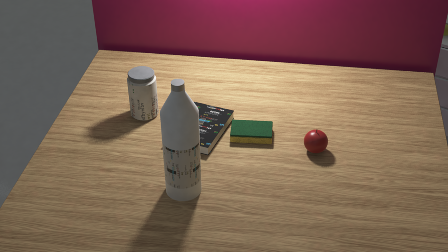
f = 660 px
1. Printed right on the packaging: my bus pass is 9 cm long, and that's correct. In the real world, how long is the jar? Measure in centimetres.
The true length of the jar, not its pixel size, is 15 cm.
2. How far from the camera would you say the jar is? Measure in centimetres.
The camera sees the jar at a depth of 181 cm.
